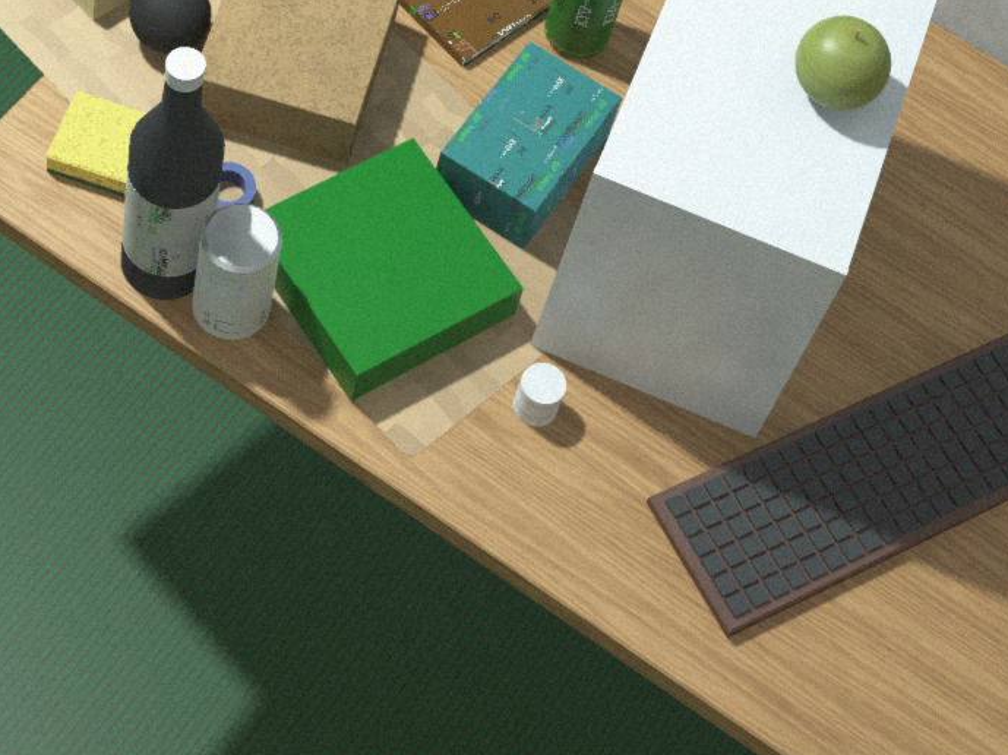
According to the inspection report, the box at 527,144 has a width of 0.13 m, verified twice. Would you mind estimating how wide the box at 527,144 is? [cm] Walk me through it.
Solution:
Physical size ≈ 13.0 cm (your figure)
So the width is 13.0 cm.
